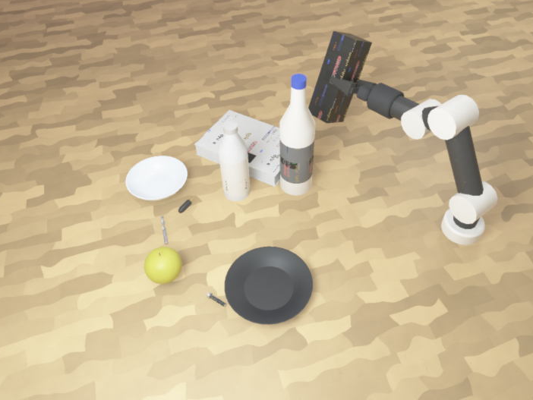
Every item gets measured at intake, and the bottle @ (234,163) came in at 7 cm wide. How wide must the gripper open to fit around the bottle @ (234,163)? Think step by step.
Physical span ≈ 7.0 cm (from the question)
Answer: 7.0 cm
